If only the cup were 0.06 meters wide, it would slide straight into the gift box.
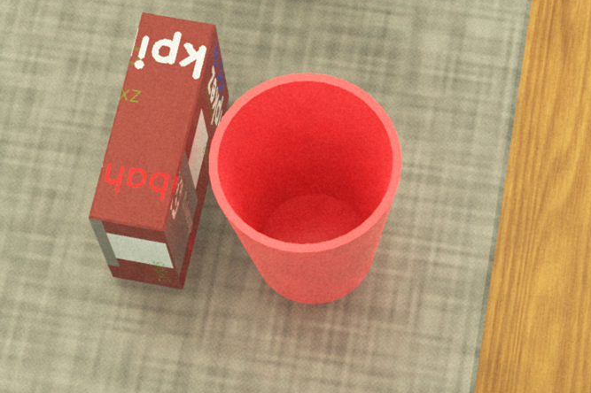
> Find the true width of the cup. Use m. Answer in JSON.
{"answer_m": 0.066}
